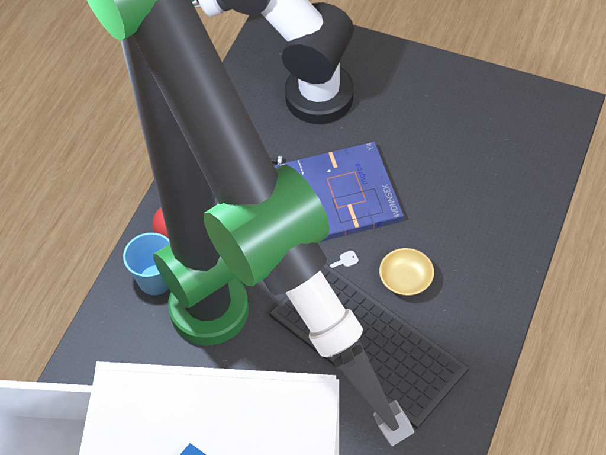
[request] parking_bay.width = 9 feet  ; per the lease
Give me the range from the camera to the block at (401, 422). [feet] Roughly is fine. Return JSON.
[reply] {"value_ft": 4}
